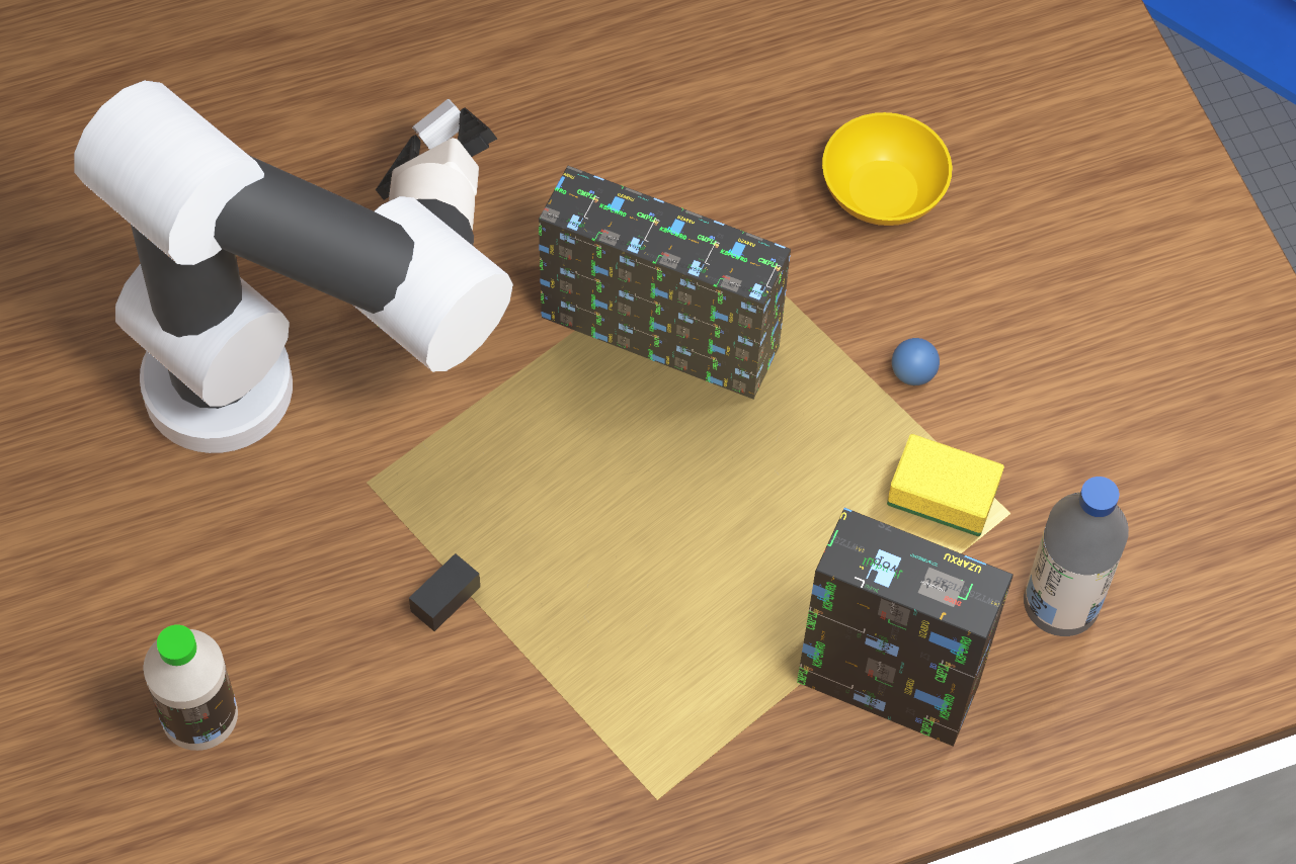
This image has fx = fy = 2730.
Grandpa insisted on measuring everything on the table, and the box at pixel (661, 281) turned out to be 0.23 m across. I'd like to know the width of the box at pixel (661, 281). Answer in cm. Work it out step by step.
Real size = 23.0 cm, as given
So the width is 23.0 cm.
